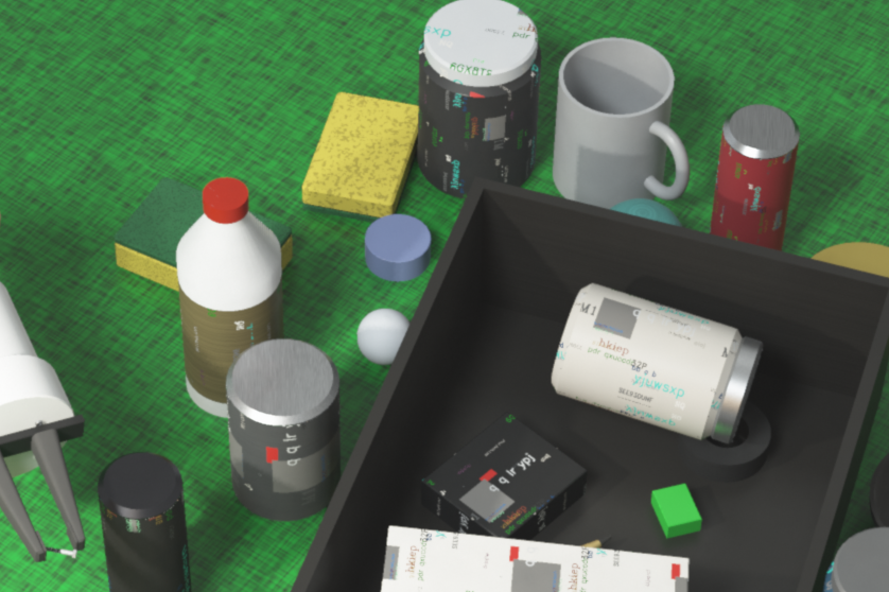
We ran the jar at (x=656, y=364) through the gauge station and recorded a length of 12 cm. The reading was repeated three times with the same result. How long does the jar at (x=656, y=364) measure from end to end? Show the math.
Real span = 12.0 cm (as stated)
So the length is 12.0 cm.
